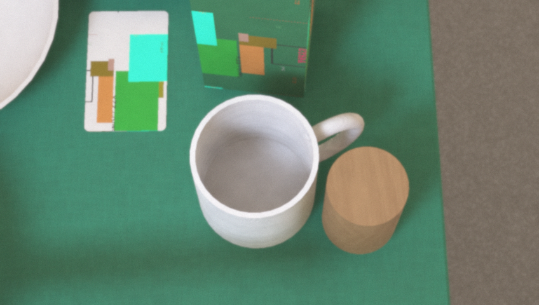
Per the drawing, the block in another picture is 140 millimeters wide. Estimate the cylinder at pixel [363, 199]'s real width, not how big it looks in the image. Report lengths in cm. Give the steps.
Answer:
Distance from the camera ≈ 68.4 cm
Endpoints: (326, 188), (401, 212)
Size in the image = √((401 - 326)² + (212 - 188)²) = 79 px
Focal length ≈ 1180 px
True size = distance from the camera × size in the image / focal length = 68.4 × 79 / 1180 = 4.6 cm
